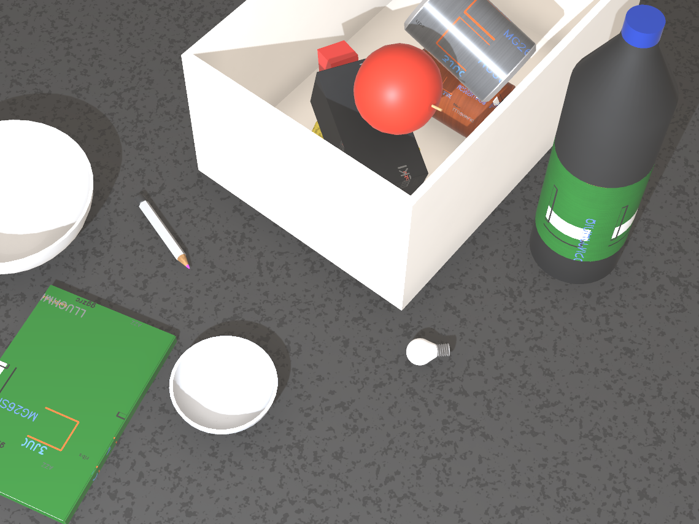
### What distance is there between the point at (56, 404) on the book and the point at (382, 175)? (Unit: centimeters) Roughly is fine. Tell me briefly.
roughly 36 centimeters

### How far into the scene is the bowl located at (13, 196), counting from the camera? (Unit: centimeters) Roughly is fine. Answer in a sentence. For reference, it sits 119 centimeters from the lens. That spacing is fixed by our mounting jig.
It's 119 centimeters, as stated.

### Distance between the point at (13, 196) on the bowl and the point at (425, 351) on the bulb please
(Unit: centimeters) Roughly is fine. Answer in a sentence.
It comes to 44 centimeters.

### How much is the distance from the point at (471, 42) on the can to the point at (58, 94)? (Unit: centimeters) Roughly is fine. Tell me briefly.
45 centimeters

